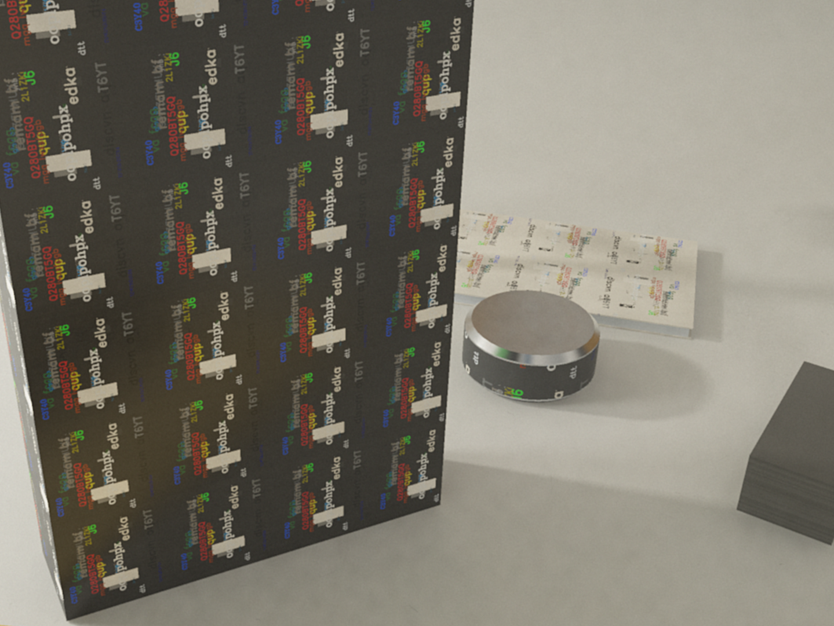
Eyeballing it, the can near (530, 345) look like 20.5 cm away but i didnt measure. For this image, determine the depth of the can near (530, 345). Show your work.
Physical size ≈ 8.2 cm
Edges: (463, 340), (597, 351)
Size in pixels = sqrt((597 - 463)^2 + (351 - 340)^2) = 134 px
Focal length ≈ 1170 px
Depth = focal length * physical size / size in pixels = 1170 * 8.2 / 134 = 71.6 cm
